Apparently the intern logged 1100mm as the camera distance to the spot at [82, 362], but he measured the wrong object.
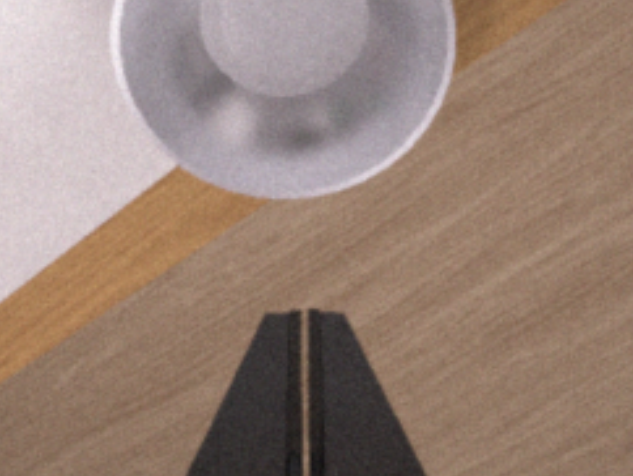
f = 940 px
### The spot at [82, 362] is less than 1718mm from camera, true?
yep

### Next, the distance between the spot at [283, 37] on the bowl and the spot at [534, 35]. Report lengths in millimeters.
882mm

